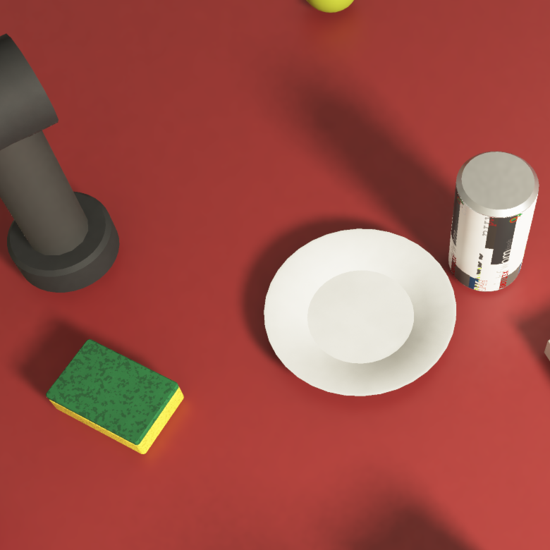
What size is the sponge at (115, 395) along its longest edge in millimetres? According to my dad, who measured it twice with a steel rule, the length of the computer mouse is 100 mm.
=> 96
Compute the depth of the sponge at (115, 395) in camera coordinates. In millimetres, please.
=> 730
